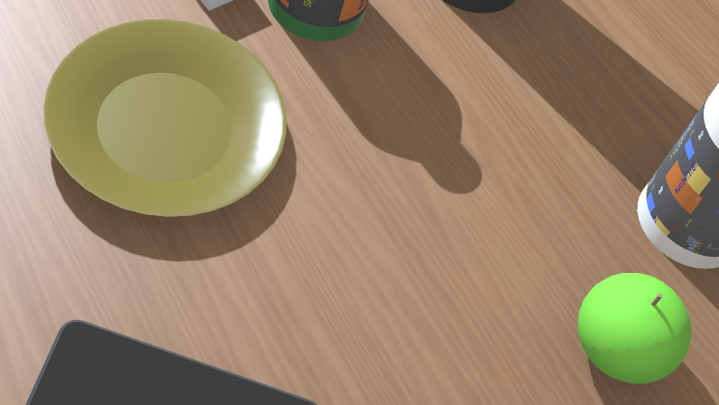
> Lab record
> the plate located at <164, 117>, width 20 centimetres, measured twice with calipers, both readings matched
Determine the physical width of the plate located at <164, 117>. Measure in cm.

20 centimetres

